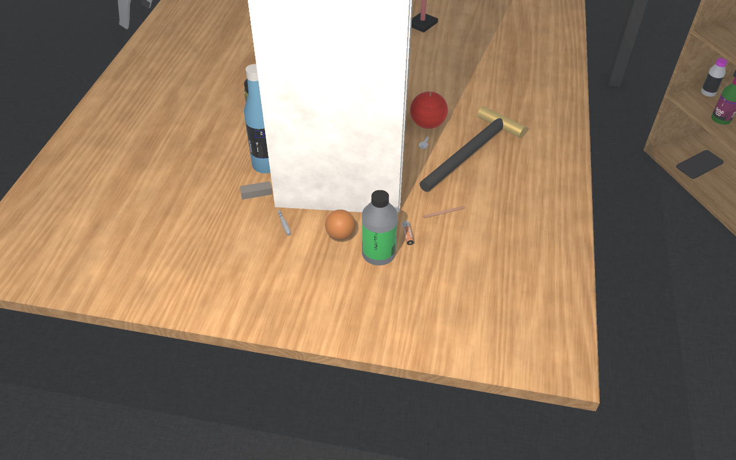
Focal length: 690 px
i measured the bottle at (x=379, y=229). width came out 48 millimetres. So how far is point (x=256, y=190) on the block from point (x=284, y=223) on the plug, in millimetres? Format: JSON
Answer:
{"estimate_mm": 85}
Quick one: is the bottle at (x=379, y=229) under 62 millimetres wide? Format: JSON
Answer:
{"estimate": true}
